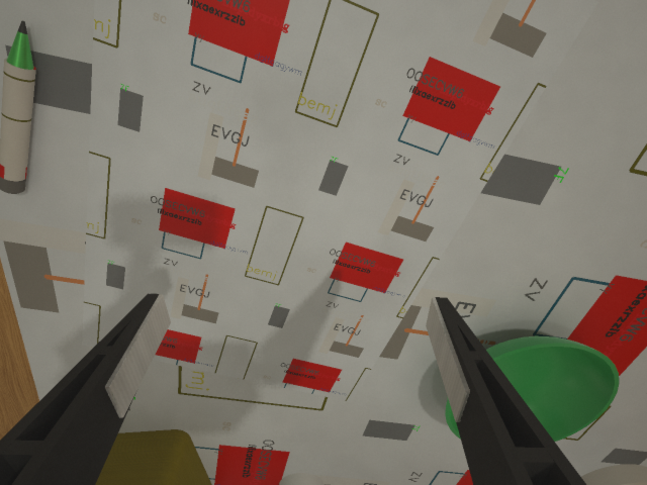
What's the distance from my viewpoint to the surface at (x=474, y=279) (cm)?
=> approx. 24.6 centimeters
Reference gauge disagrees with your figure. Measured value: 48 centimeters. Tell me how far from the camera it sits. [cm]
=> 48 centimeters
